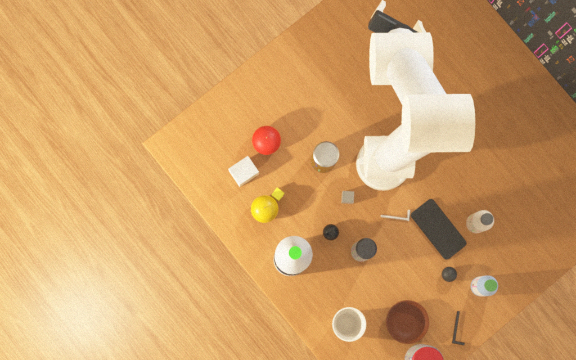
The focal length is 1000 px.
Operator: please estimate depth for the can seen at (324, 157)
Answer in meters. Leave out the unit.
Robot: 2.5
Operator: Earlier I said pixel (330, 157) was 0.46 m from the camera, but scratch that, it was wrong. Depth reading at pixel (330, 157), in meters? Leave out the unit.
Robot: 2.5
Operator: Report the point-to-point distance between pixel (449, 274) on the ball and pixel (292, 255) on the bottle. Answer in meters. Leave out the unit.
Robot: 0.49
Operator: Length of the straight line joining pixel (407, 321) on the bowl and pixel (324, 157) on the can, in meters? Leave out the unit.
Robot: 0.48
